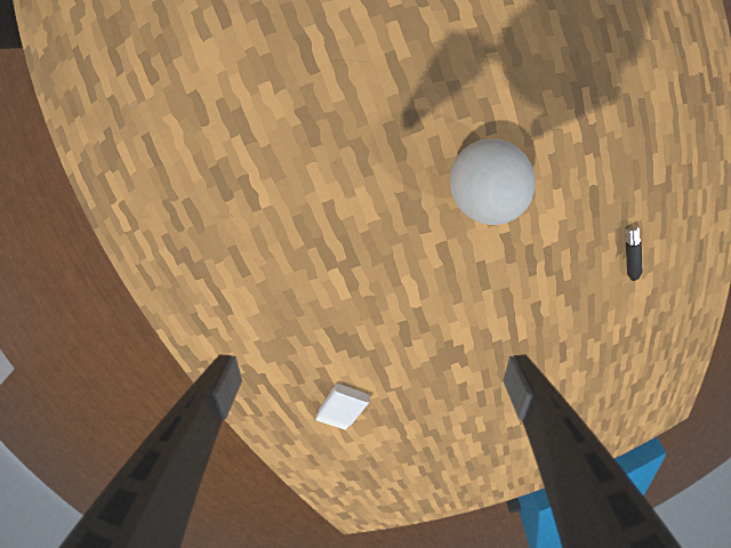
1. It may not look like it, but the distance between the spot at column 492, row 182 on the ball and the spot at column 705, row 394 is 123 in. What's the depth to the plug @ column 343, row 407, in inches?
14 in
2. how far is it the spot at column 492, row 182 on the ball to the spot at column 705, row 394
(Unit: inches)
123 in
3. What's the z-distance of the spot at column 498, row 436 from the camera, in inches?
17 in
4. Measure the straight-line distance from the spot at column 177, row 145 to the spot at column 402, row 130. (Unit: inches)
7 in
